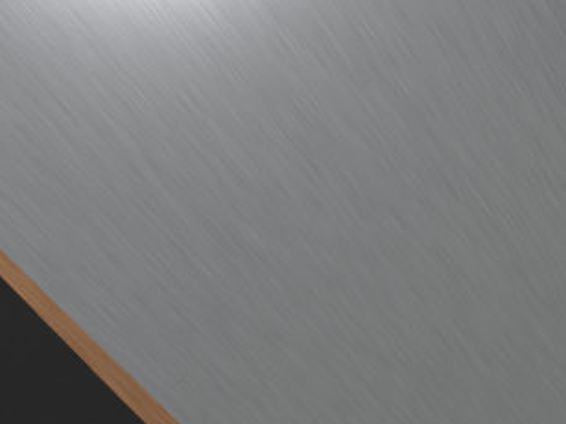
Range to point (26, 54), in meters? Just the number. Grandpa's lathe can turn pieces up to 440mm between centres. 0.361
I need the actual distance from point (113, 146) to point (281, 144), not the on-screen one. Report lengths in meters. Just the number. 0.069
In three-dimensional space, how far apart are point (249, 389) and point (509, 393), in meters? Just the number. 0.126
